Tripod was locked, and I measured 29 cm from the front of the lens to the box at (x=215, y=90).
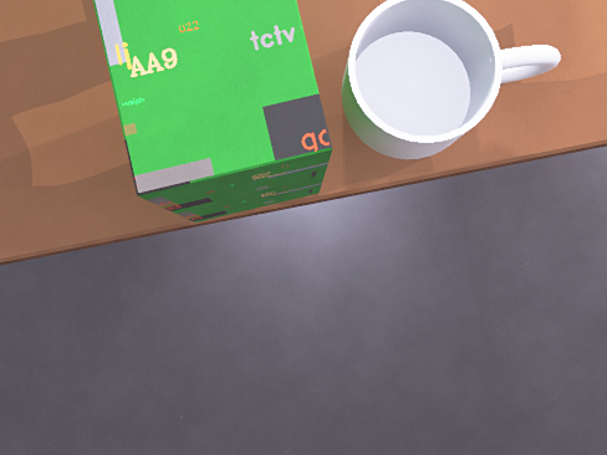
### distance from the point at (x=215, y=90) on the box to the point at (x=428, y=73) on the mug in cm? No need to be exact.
19 cm

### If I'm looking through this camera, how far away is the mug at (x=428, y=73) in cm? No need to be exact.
46 cm

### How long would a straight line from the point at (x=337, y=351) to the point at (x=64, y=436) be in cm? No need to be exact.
30 cm

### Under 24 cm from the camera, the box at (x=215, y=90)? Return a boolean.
False

